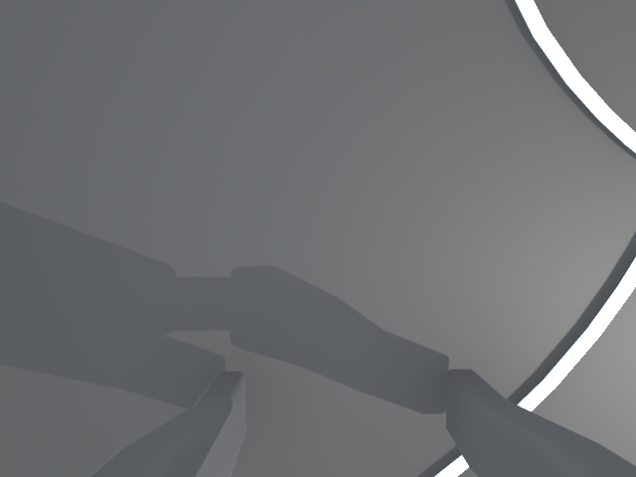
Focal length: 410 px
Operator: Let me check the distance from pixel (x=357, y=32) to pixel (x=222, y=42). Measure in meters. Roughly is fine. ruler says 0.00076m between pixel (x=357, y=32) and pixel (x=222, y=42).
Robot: About 0.05m, going by the photo. Is 0.00076m a typo?
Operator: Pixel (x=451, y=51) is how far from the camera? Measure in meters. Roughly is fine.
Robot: 0.14m
